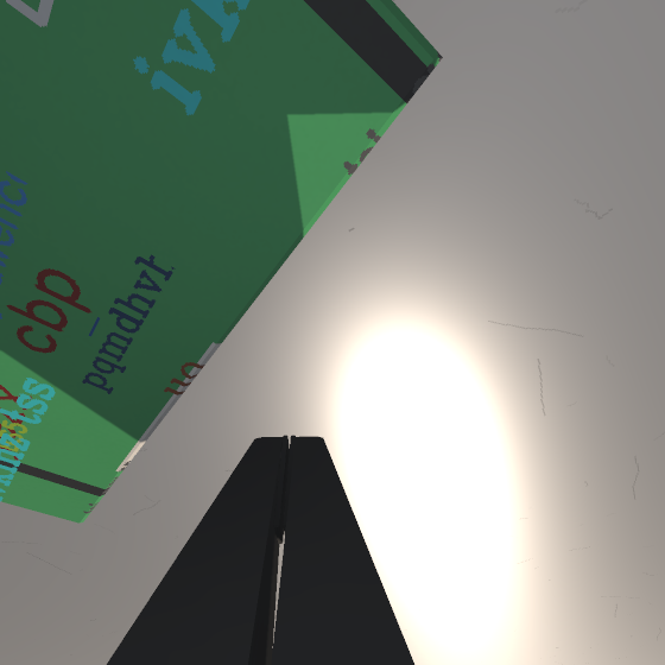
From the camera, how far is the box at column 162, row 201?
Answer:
1.8 inches
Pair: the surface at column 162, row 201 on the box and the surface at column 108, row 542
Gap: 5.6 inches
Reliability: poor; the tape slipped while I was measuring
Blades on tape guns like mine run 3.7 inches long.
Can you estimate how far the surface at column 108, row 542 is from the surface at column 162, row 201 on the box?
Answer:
9.8 inches
